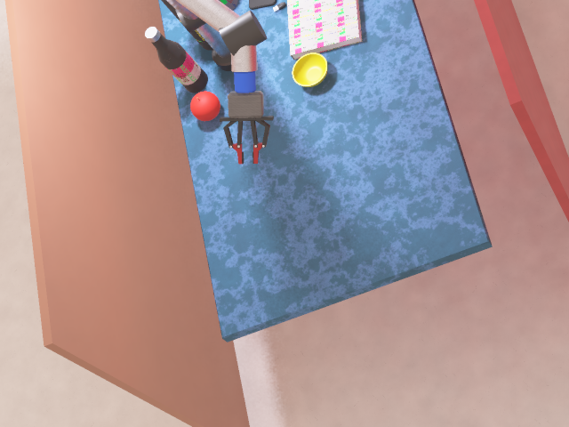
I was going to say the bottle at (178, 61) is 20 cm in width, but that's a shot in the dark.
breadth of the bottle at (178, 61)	6 cm
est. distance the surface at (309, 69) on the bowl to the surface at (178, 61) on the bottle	30 cm
